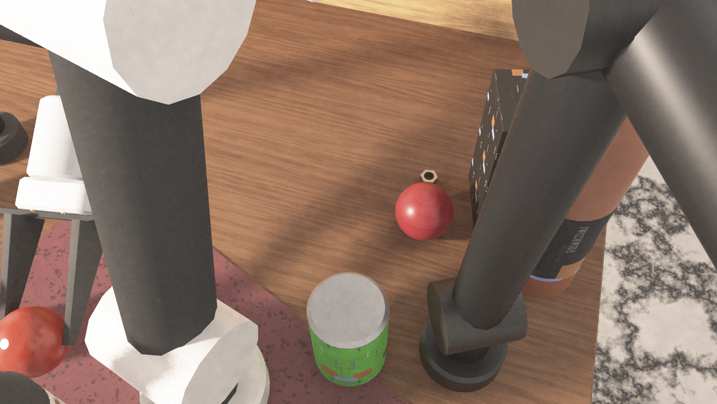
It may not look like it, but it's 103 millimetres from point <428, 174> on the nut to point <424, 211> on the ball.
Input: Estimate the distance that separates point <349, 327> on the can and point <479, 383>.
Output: I get 141 millimetres.
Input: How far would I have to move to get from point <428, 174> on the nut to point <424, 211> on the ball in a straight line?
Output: 103 millimetres
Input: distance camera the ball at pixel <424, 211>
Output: 596 millimetres from the camera.
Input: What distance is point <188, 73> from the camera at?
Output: The depth is 253 millimetres.
